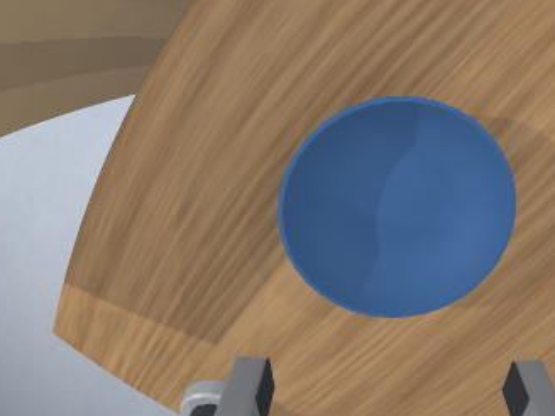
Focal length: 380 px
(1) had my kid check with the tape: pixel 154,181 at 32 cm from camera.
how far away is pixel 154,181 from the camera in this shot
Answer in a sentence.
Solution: You said it's 32 cm.
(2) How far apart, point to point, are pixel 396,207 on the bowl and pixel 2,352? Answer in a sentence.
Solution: I get 275 cm.
